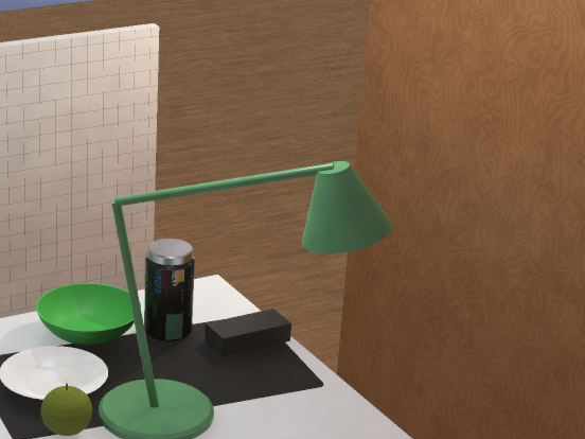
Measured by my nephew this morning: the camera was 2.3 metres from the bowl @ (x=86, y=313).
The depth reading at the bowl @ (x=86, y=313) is 2.3 metres.
